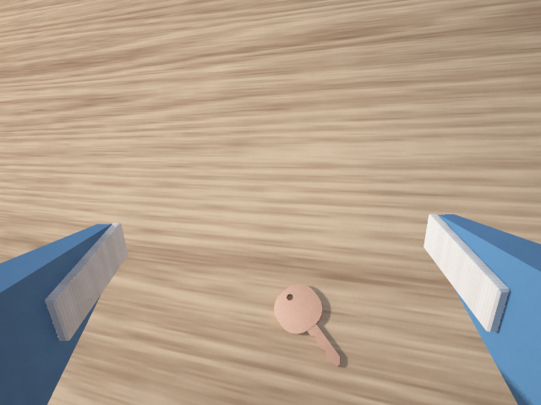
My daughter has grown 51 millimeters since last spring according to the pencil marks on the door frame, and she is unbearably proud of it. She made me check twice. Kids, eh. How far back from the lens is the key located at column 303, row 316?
209 millimeters.
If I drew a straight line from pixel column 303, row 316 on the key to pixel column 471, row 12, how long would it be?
291 millimeters.
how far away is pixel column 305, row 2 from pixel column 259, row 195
241 millimeters.
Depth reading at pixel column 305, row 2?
380 millimeters.
